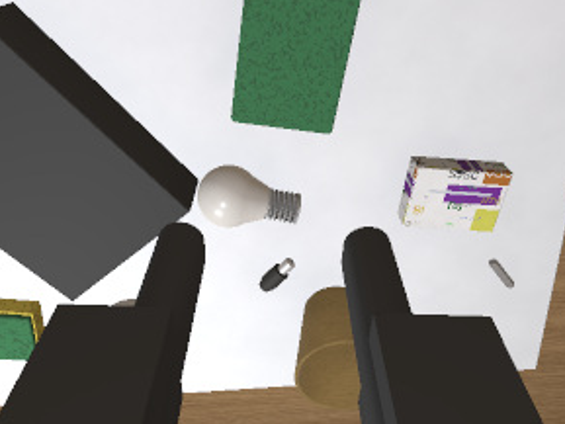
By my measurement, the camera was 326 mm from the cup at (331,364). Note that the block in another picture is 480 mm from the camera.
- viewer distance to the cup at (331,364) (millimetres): 326
